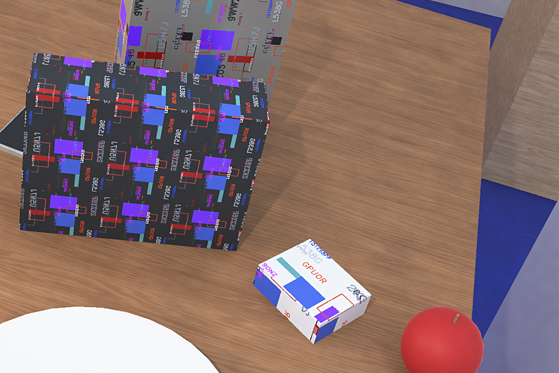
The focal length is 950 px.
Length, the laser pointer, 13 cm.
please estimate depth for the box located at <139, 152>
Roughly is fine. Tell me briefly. 83 cm or so.
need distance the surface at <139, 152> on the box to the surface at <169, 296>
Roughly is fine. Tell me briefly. Straight line: 13 cm.
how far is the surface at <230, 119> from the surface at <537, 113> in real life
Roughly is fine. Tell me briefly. Close to 150 cm.
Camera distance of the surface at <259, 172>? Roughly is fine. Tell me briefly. About 102 cm.
